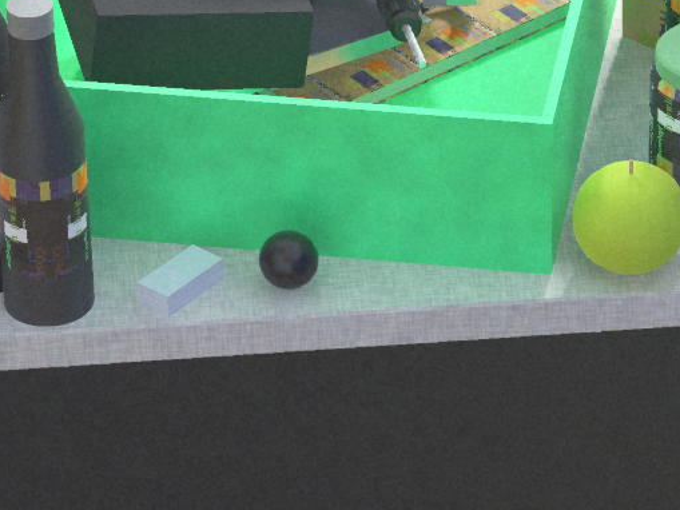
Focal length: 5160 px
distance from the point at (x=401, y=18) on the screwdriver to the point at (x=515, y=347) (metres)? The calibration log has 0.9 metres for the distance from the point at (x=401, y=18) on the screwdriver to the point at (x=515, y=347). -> 0.9 metres.
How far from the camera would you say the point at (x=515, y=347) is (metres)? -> 4.2 metres.
